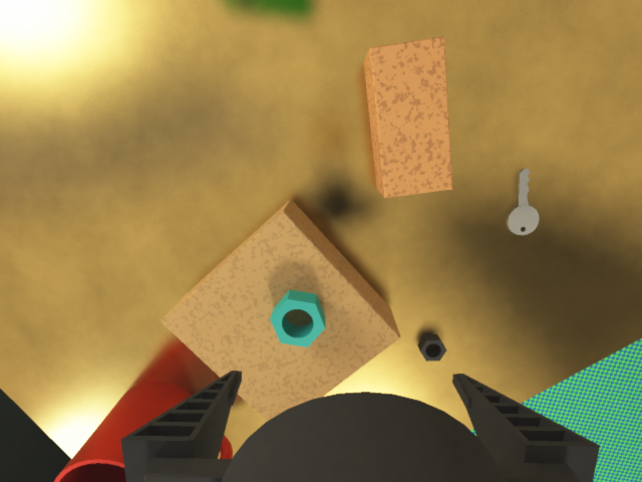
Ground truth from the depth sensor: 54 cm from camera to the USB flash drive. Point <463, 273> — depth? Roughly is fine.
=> Roughly 32 cm.
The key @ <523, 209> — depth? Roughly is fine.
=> Roughly 30 cm.
